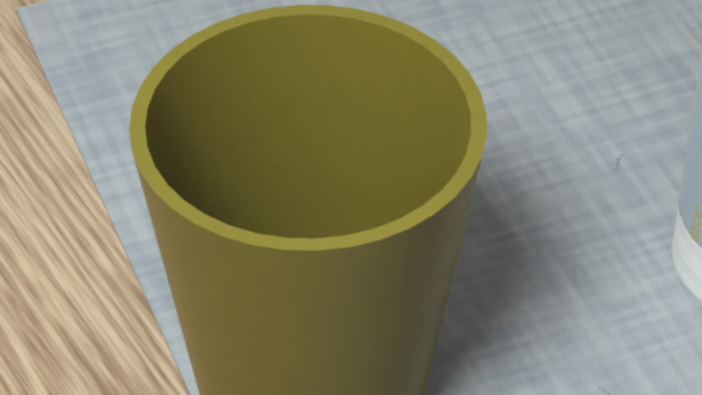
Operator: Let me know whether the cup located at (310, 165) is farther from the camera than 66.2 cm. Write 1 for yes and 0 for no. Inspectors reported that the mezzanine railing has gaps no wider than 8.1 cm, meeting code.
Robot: 0
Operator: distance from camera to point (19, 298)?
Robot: ~49.2 cm
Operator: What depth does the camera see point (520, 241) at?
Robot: ~50.3 cm
